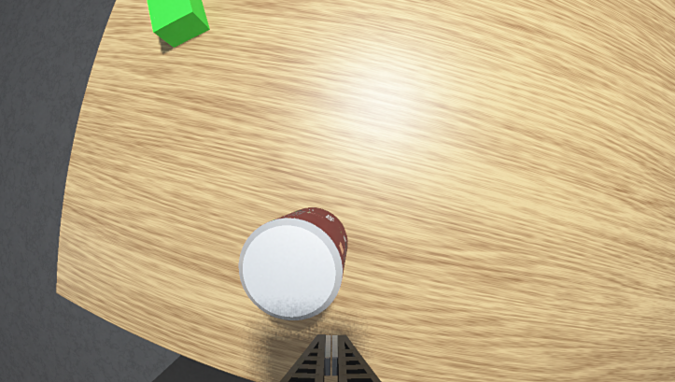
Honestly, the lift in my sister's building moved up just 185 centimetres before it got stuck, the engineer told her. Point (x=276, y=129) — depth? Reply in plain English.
The camera is separated from point (x=276, y=129) by 33.4 centimetres.
